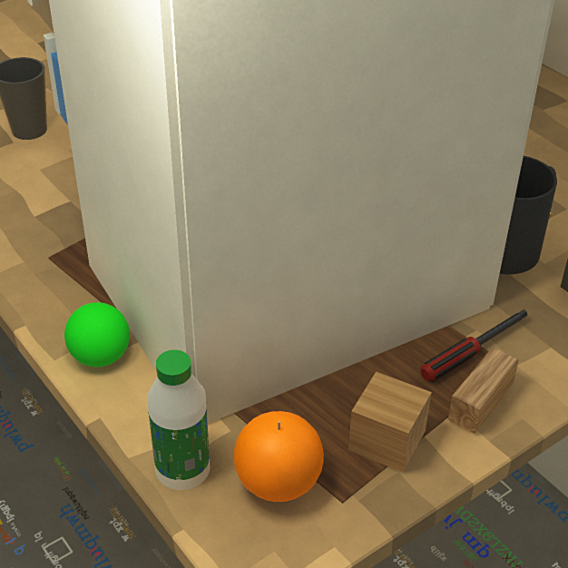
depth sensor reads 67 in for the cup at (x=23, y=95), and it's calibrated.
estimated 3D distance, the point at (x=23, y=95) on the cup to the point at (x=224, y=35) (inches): 33.2
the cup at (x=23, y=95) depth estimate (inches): 67
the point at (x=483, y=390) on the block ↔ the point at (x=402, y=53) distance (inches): 17.3
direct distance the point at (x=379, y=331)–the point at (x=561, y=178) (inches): 21.1
